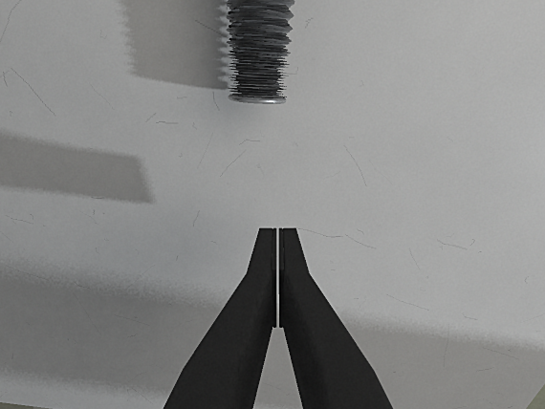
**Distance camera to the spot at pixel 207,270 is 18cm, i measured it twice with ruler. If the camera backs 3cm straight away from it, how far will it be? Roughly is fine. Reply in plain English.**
That would be 21cm.

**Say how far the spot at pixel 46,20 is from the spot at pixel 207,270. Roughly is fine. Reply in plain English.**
Straight line: 16cm.

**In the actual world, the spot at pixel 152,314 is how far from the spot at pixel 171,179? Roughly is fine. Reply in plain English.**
I get 12cm.

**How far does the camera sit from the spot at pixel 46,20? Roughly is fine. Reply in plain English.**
That's 12cm.

